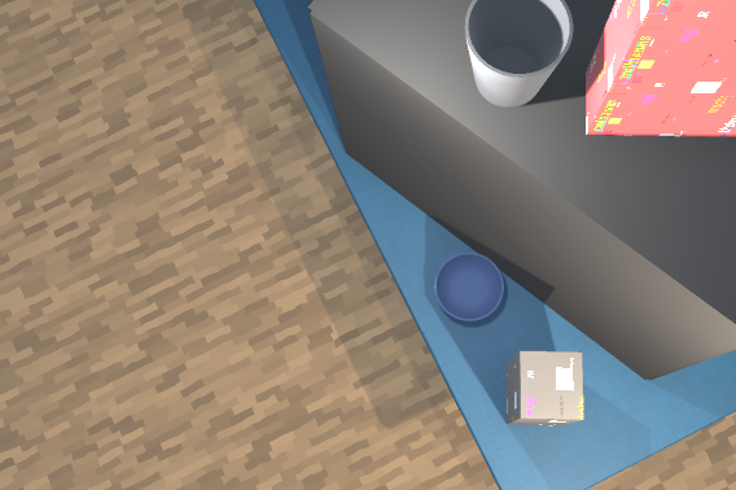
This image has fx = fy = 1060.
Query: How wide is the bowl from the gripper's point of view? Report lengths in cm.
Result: 8.9 cm
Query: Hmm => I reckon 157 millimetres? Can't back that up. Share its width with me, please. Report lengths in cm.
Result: 8.9 cm
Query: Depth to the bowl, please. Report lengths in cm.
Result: 139.4 cm
